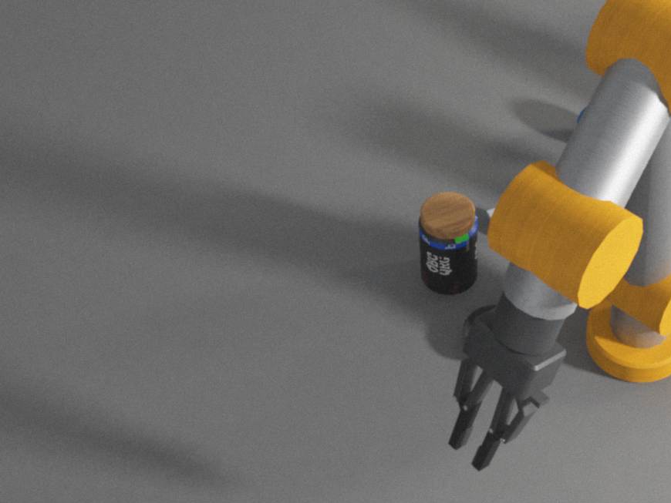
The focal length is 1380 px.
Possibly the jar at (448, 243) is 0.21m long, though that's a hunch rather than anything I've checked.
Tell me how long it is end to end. 0.13m
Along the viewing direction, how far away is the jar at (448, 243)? 1.59m
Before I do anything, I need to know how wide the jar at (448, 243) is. 0.07m
